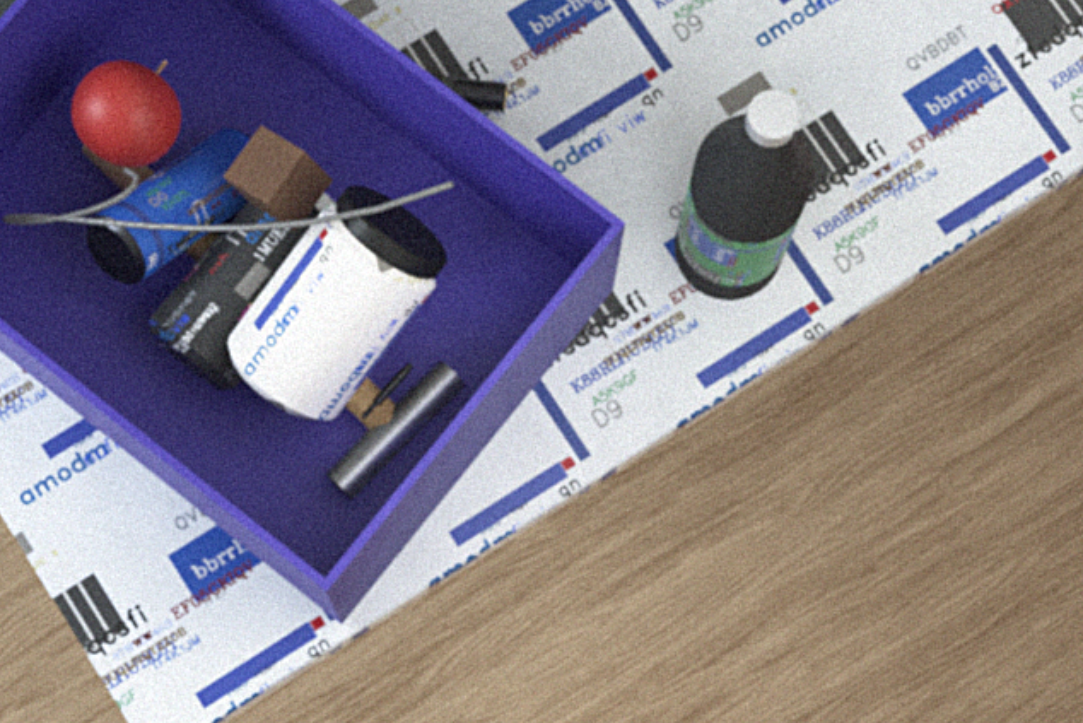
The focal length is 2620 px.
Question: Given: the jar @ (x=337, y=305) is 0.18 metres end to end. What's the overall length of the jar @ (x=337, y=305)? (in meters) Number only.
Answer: 0.18

